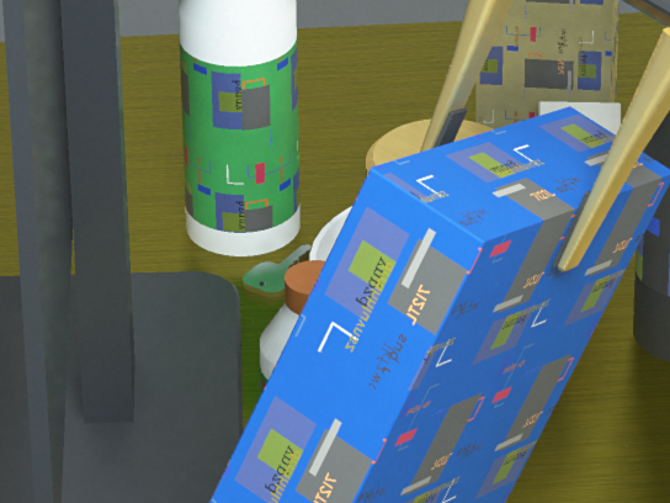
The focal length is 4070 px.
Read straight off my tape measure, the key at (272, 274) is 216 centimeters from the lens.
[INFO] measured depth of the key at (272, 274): 216 centimeters
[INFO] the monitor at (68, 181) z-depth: 197 centimeters
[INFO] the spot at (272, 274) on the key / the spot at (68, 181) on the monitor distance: 22 centimeters
